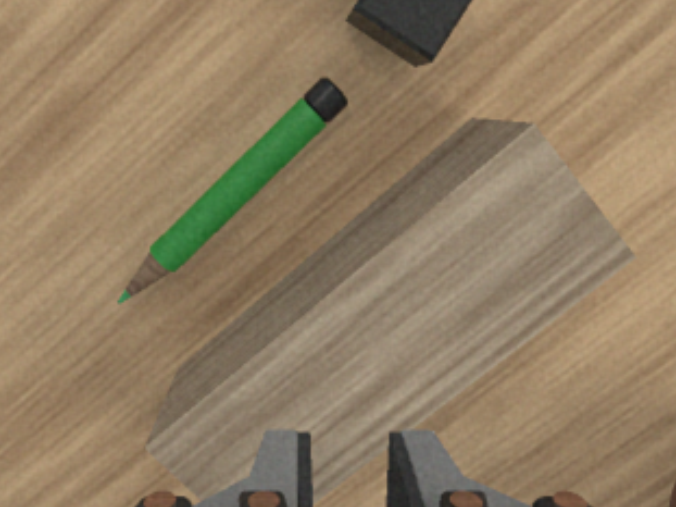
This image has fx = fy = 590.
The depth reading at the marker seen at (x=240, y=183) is 175 mm.
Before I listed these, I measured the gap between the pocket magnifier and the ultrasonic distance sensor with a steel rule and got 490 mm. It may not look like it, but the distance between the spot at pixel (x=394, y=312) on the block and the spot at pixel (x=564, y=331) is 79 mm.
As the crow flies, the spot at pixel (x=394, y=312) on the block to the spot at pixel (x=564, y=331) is 79 mm.
